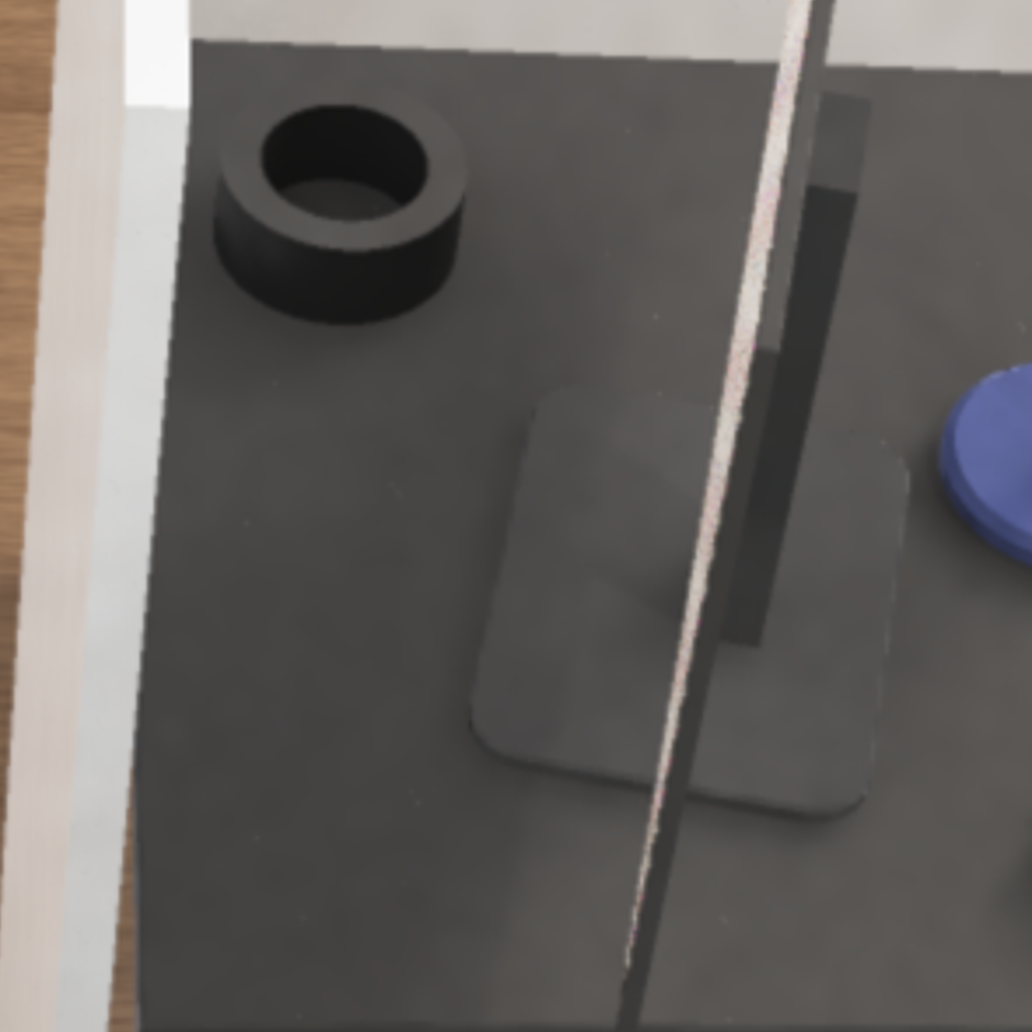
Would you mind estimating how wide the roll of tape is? approx. 0.1 m
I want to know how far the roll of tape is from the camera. approx. 2.2 m
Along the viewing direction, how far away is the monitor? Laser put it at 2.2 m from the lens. 2.2 m
